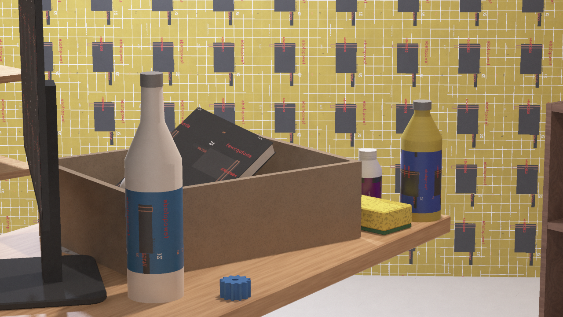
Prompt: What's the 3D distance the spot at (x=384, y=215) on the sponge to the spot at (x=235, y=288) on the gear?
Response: Measured point to point, the spot at (x=384, y=215) on the sponge and the spot at (x=235, y=288) on the gear are 40 centimeters apart.

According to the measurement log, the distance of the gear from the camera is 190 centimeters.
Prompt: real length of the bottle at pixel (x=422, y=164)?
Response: The overall length of the bottle at pixel (x=422, y=164) works out to 20 centimeters.

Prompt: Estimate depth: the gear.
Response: The distance from the camera to the gear is 190 centimeters.

